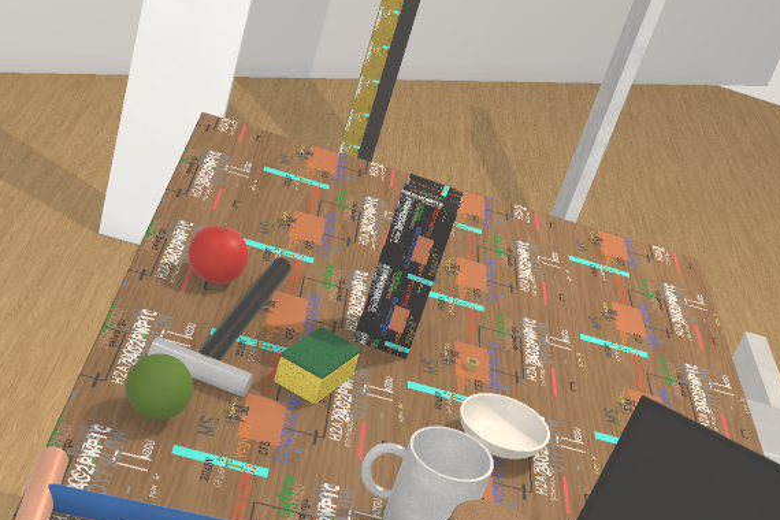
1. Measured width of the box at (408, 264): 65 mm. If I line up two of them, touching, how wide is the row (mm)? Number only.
130
